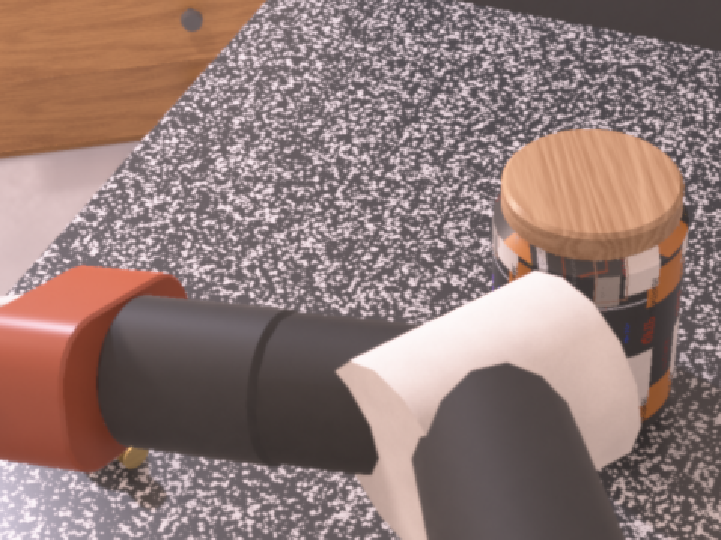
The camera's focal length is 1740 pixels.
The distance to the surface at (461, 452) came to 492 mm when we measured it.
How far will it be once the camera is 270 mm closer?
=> 222 mm.
